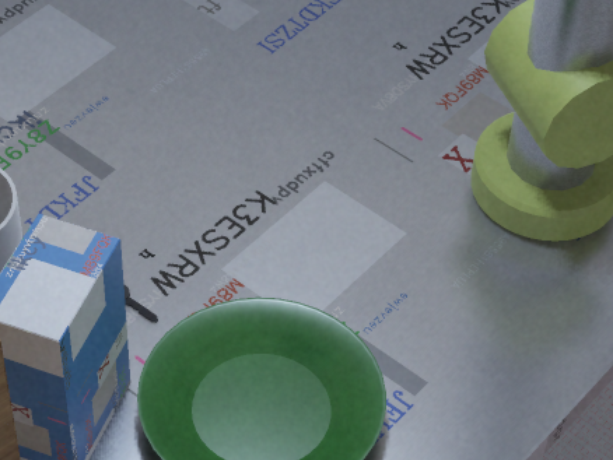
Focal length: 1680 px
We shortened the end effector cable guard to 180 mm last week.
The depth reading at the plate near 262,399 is 1206 mm.
